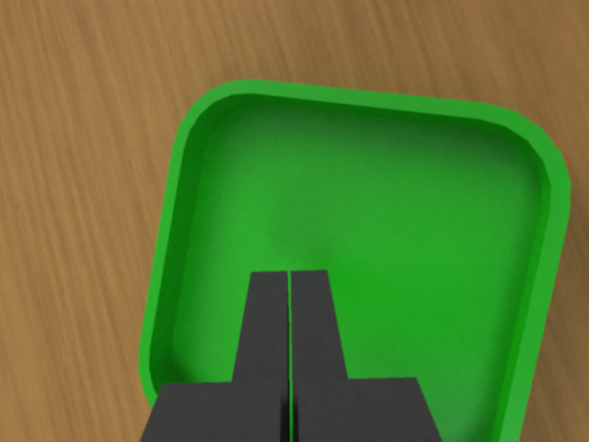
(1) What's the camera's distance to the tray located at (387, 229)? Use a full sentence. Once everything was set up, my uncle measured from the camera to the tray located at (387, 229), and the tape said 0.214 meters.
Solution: The distance between the lens and the tray located at (387, 229) is 0.214 meters.
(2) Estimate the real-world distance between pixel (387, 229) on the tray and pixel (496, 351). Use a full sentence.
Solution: The direct distance between pixel (387, 229) on the tray and pixel (496, 351) works out to 0.07 meters.
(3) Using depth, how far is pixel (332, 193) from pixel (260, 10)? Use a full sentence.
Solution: As the crow flies, pixel (332, 193) to pixel (260, 10) is 0.104 meters.
